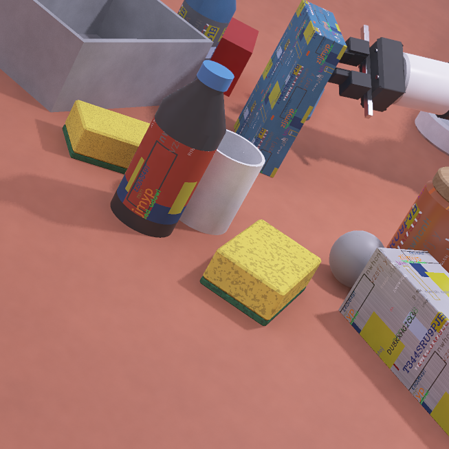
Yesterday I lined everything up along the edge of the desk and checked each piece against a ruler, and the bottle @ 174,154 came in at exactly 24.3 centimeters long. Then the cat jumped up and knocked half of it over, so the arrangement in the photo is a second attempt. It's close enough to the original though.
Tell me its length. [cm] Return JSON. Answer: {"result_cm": 24.3}
